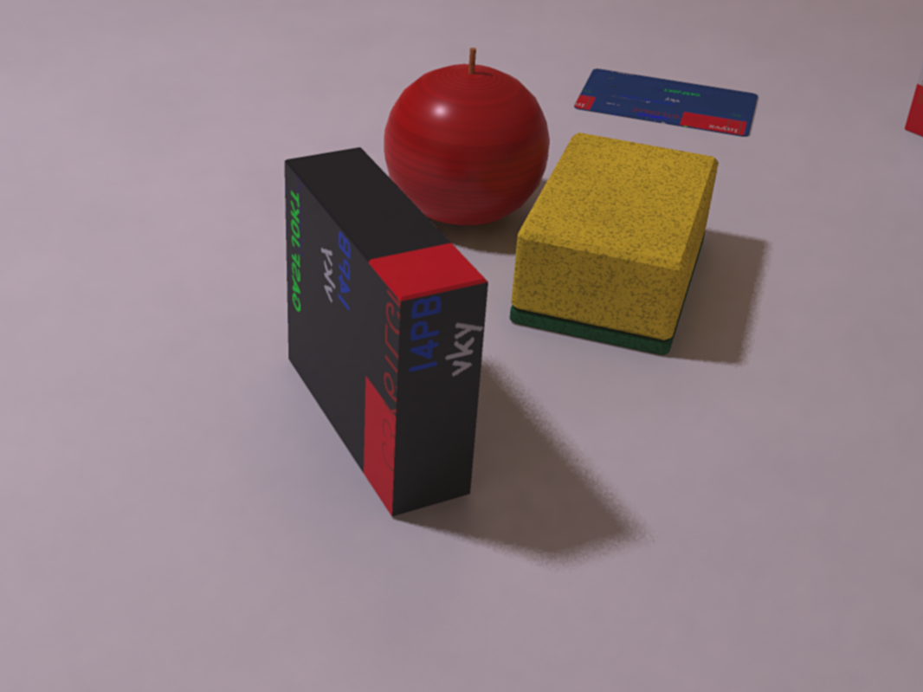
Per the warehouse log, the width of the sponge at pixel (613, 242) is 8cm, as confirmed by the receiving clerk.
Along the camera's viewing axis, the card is 82cm out.
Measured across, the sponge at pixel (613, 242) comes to 8cm.
